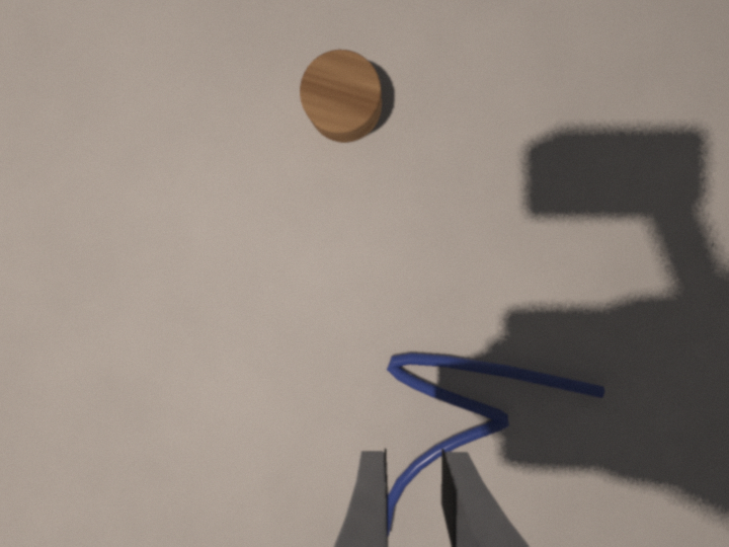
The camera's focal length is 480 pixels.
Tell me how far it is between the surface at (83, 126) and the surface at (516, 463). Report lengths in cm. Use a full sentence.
Taking depth into account, the surface at (83, 126) and the surface at (516, 463) are 26 cm apart.
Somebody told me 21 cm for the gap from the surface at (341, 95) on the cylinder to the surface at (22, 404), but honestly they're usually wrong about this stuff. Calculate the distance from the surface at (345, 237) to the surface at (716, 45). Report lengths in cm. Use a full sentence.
As the crow flies, the surface at (345, 237) to the surface at (716, 45) is 18.3 cm.
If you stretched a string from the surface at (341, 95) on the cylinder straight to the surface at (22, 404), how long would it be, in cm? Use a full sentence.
The straight-line distance between the surface at (341, 95) on the cylinder and the surface at (22, 404) is 21.6 cm.
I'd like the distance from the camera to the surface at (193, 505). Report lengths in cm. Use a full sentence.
The z-distance from the camera to the surface at (193, 505) is 23.6 cm.
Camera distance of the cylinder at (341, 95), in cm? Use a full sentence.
The camera is separated from the cylinder at (341, 95) by 19.7 cm.
